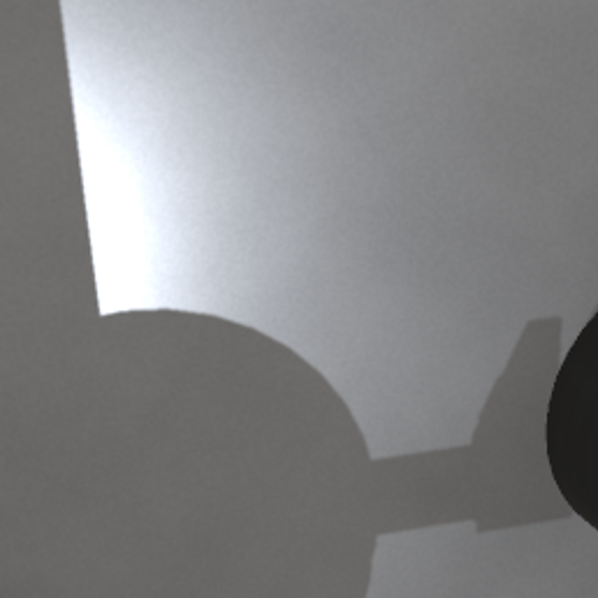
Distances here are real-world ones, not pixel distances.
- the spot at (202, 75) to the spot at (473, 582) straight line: 101mm
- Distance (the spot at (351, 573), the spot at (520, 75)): 86mm
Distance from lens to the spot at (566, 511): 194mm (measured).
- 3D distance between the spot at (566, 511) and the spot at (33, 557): 92mm
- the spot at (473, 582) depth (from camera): 192mm
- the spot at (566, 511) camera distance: 194mm
